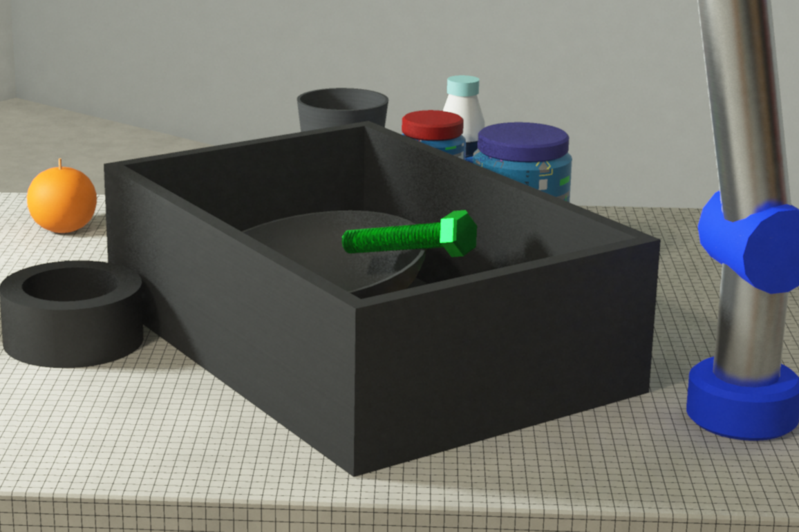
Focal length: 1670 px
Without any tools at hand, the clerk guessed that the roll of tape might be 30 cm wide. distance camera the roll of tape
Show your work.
Real span: about 10.8 cm
Edge pixels: (1, 317), (142, 310)
Span in pixels = sqrt((142 - 1)^2 + (317 - 310)^2) = 141 px
Depth = focal length * real span / span in pixels = 1670 * 10.8 / 141 = 127.9 cm
